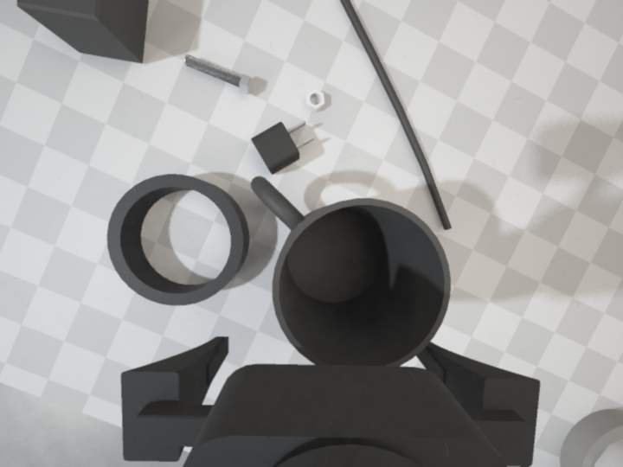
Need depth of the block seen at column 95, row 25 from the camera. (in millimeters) Approximately 154 mm.
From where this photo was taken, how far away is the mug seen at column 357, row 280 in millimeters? Close to 209 mm.
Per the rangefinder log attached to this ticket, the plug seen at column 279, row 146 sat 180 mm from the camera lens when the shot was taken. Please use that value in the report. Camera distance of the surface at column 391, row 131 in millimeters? Depth: 206 mm.
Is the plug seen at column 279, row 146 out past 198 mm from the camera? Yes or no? no
